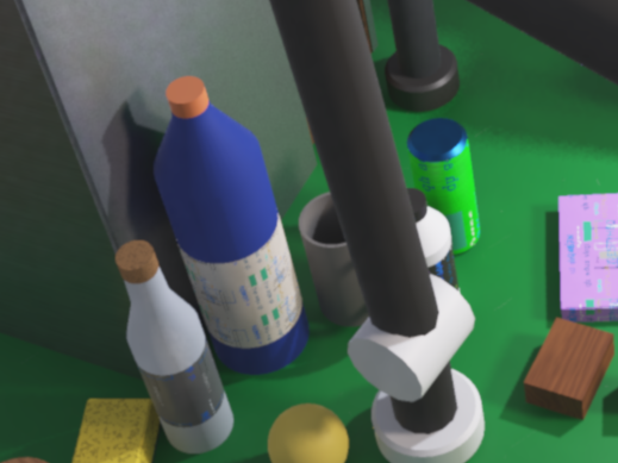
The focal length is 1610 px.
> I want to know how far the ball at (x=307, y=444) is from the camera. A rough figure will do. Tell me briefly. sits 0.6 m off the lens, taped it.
You said it's 0.6 m.
